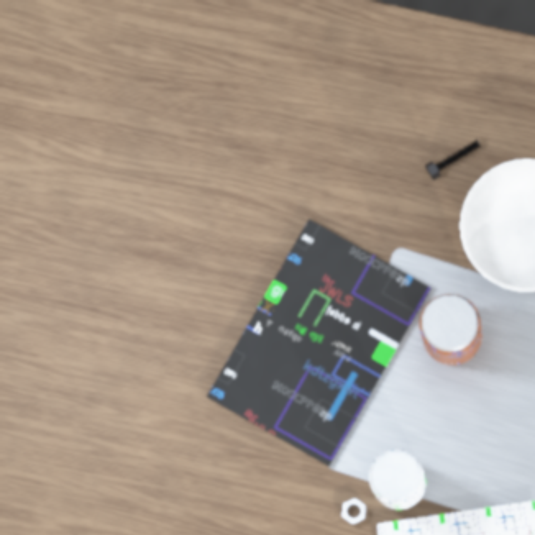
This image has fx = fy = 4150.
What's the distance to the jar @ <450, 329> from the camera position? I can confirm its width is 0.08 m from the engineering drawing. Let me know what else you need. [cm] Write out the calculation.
Physical size ≈ 8.0 cm (your figure)
Endpoints: (420, 329), (481, 329)
Size in the image = 481 − 420 = 61 px
Distance from the camera = focal length × physical size ÷ size in the image = 4150 × 8.0 ÷ 61 = 544.3 cm
